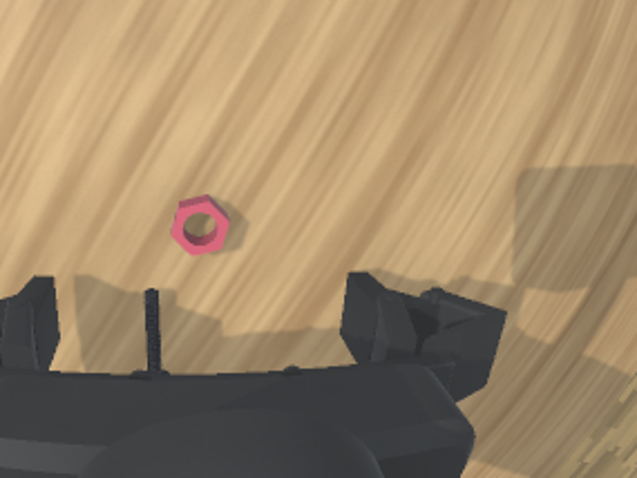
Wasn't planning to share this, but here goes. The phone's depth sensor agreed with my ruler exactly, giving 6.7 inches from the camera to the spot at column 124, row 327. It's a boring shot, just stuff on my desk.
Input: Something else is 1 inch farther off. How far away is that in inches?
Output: Going by the figure you gave, it's 7.7 inches.
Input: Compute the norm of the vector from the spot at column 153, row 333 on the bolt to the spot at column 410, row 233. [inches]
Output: The straight-line distance between the spot at column 153, row 333 on the bolt and the spot at column 410, row 233 is 3.7 inches.
